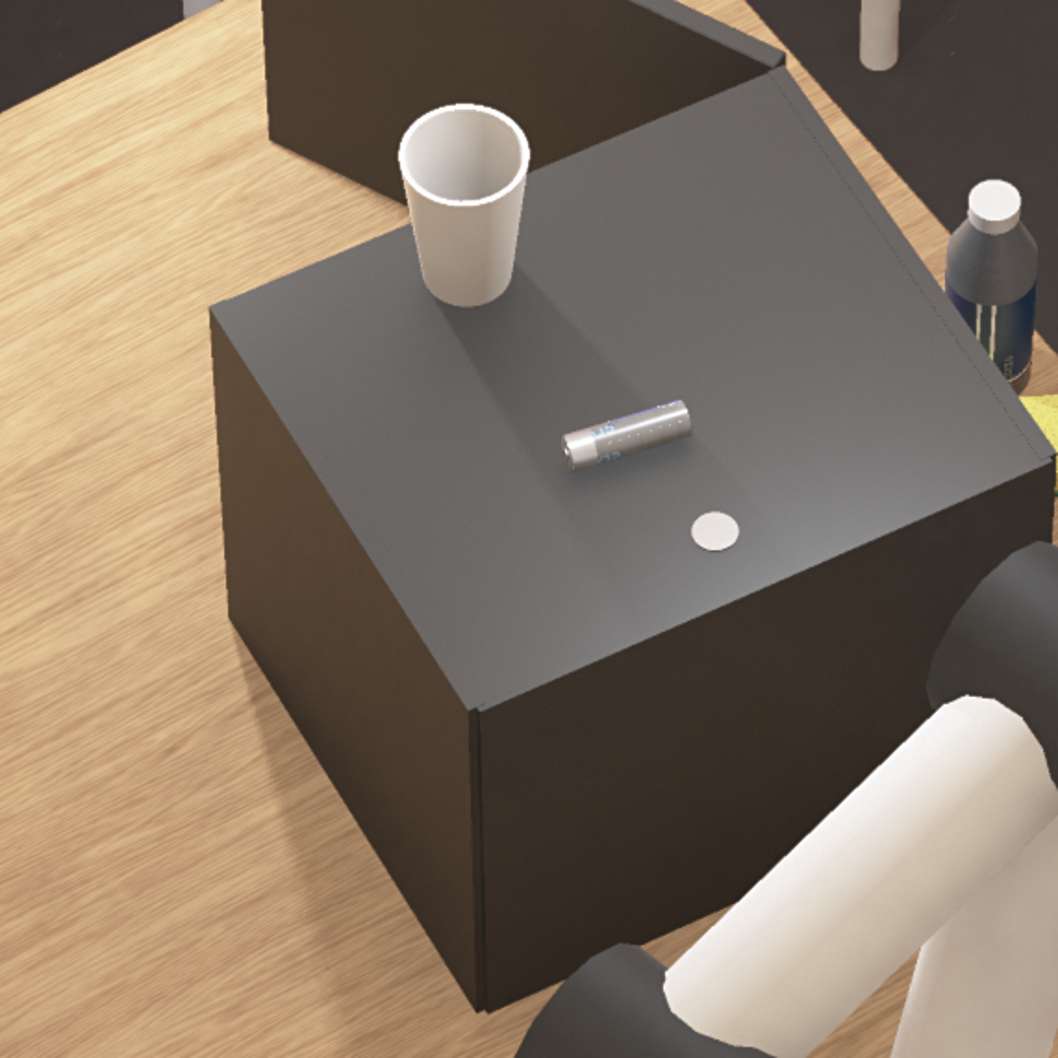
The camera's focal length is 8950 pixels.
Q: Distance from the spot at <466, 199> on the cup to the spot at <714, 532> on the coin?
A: 0.25 metres
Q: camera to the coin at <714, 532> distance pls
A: 4.92 metres
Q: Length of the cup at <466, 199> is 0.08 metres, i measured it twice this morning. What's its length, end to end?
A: 0.08 metres
